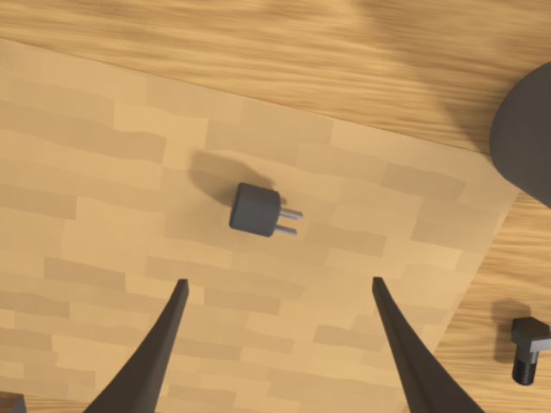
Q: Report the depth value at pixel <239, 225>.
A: 24.5 centimetres.
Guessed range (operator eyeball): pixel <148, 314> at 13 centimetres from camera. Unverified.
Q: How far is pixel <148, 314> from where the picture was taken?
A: 30.8 centimetres.
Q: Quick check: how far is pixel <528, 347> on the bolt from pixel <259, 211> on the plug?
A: 23.5 centimetres.
